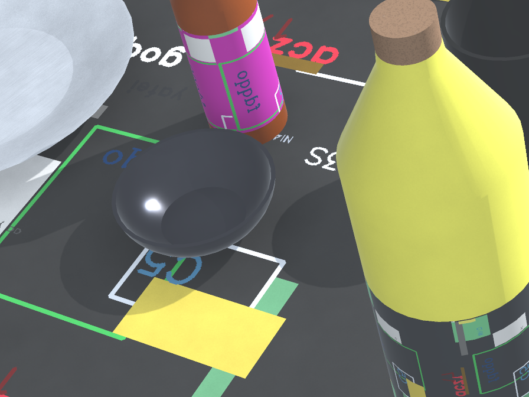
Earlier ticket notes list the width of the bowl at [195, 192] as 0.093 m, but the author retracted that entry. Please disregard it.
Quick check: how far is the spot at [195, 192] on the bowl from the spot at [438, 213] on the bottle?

0.4 m

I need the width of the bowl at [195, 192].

0.111 m

